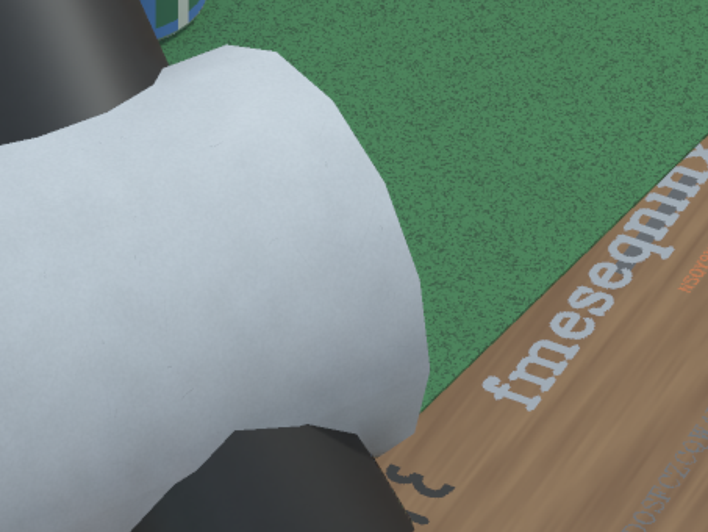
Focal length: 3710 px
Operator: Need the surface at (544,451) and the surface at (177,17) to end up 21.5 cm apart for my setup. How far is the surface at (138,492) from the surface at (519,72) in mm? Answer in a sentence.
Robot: From the surface at (138,492) to the surface at (519,72) it is 777 millimetres.
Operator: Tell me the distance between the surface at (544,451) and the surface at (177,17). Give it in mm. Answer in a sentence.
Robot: The straight-line distance between the surface at (544,451) and the surface at (177,17) is 288 millimetres.
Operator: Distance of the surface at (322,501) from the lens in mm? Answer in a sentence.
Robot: The distance between the lens and the surface at (322,501) is 770 millimetres.
